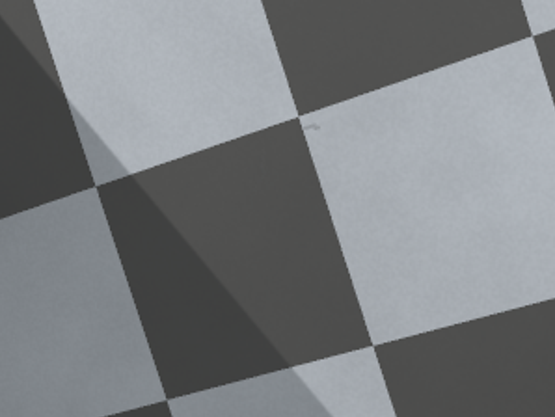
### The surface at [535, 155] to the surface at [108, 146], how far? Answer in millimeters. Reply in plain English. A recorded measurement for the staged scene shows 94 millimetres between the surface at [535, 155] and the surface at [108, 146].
From what you told me, 94 millimetres.

